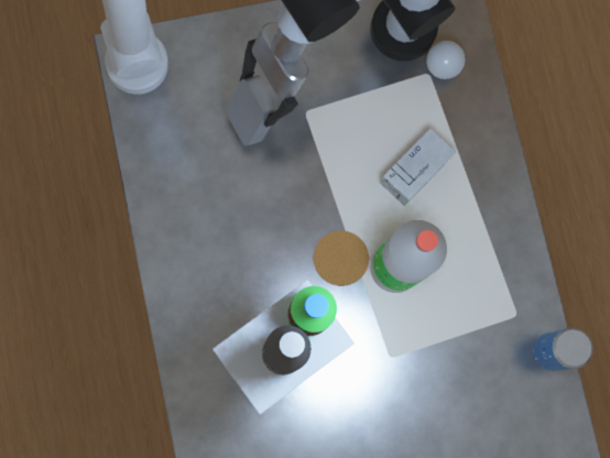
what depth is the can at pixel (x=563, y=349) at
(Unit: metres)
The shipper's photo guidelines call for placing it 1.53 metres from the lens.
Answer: 1.74 metres
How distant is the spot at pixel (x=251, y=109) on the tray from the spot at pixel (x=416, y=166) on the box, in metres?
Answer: 0.3 metres
